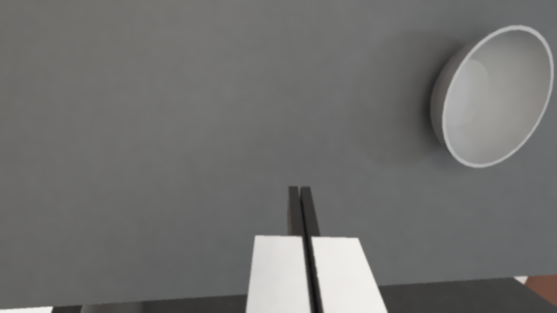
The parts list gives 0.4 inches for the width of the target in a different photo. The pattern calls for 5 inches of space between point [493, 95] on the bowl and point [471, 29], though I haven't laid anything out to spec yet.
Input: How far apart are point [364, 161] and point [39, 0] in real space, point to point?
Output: Approx. 10.1 inches
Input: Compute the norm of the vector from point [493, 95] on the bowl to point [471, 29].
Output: Approx. 2.7 inches
